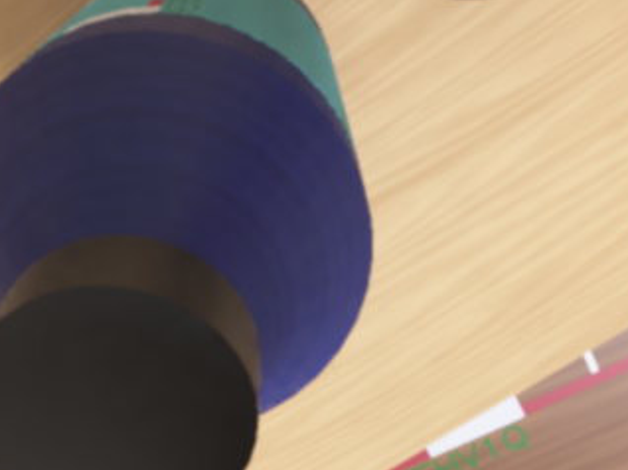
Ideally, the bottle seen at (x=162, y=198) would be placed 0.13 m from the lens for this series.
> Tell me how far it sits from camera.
0.11 m
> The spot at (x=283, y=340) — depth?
0.12 m
